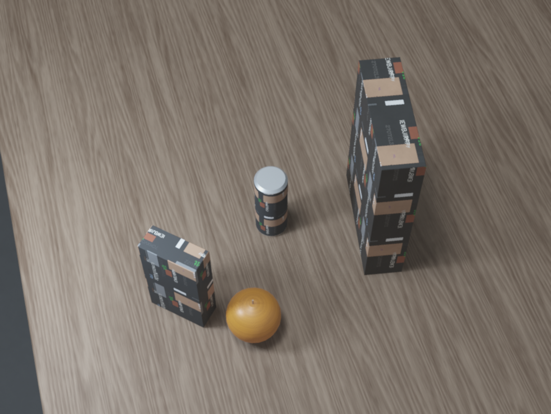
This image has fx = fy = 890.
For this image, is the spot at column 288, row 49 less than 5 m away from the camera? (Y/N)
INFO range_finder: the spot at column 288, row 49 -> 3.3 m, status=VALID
Y
